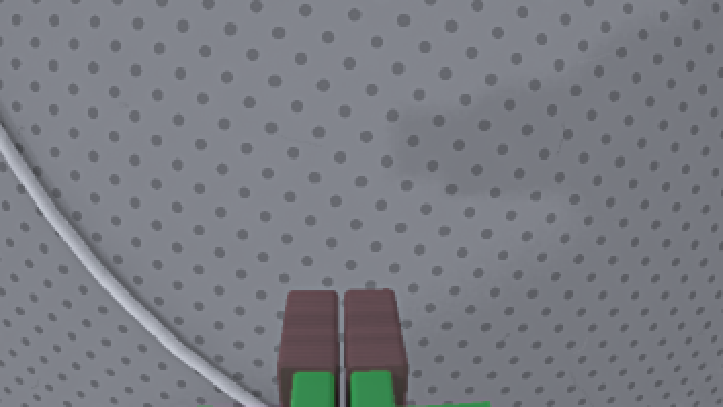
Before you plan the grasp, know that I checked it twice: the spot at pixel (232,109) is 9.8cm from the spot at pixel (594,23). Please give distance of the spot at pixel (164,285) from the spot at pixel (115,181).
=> 3.4cm
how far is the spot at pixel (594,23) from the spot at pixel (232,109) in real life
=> No need to estimate: it's 9.8cm.
